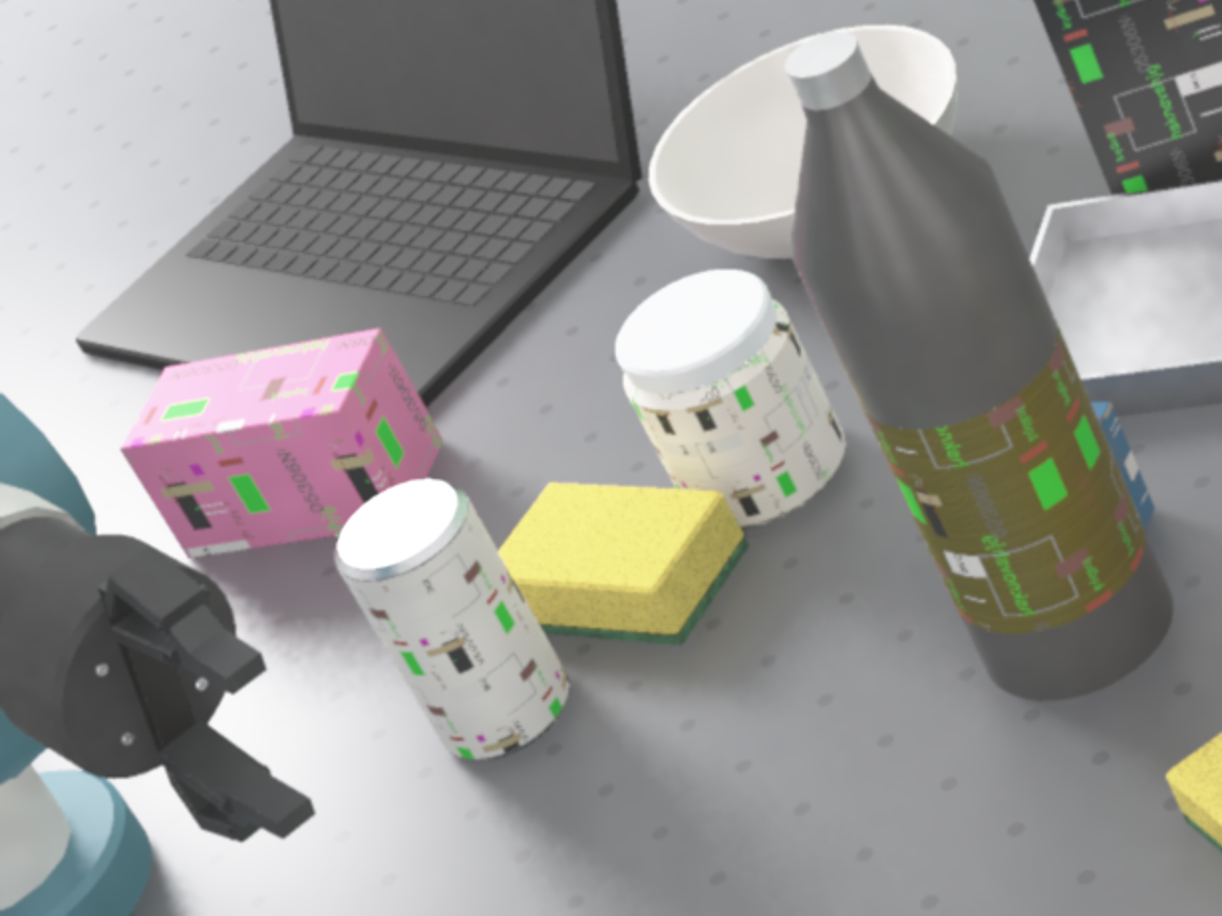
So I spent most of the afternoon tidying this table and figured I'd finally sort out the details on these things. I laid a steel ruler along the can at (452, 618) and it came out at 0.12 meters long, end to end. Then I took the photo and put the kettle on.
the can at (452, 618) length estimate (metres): 0.12
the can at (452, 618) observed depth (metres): 1.37
